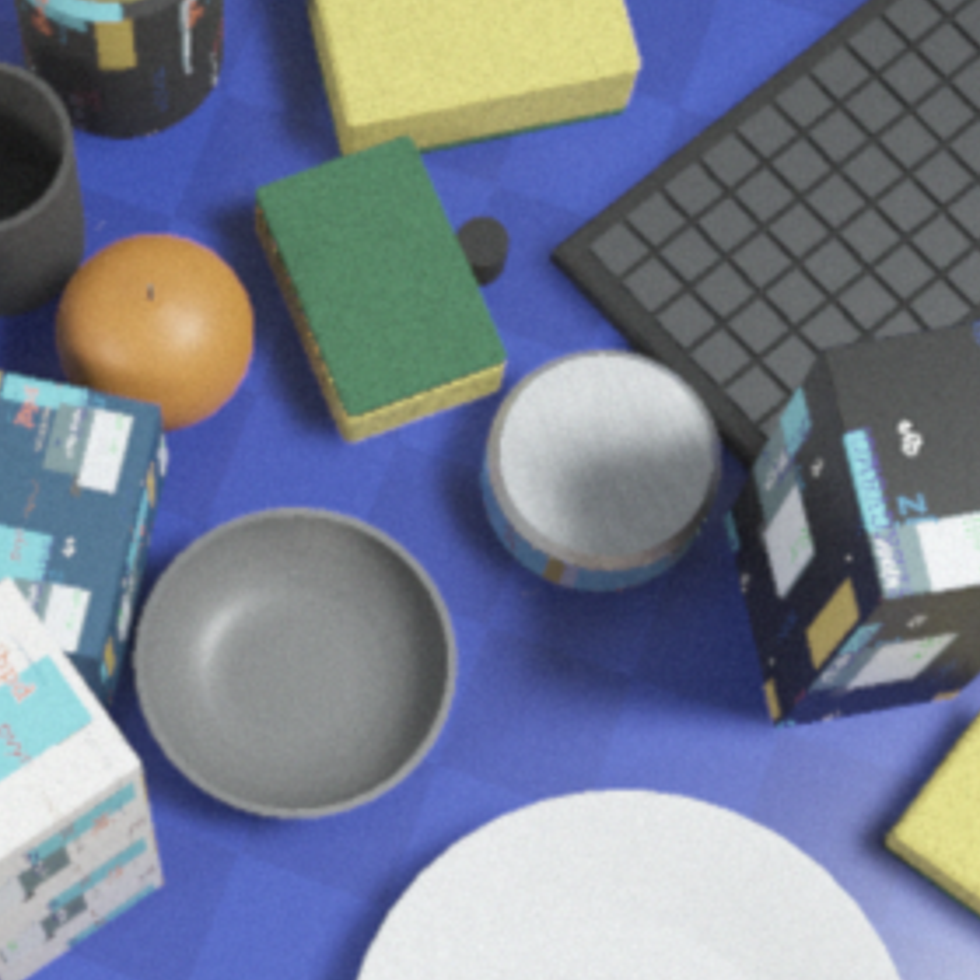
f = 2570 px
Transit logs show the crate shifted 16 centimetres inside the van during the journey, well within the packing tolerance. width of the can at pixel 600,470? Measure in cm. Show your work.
Distance: about 93.3 cm
Edge pixels: (484, 470), (719, 470)
Size in pixels = 719 - 484 = 235 px
Actual size = distance * size in pixels / focal length = 93.3 * 235 / 2570 = 8.5 cm
